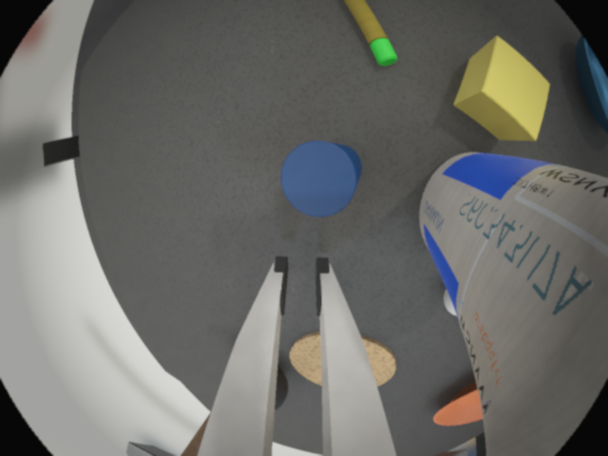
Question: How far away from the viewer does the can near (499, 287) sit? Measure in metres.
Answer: 0.027

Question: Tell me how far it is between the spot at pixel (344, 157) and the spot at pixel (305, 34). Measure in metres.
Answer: 0.093

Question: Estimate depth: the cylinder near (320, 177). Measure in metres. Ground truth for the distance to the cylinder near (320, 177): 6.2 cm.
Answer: 0.062

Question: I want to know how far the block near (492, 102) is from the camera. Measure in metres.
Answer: 0.046

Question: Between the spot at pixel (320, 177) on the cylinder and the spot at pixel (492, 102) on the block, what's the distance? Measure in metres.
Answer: 0.075

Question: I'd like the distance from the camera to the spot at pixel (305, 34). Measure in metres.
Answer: 0.081

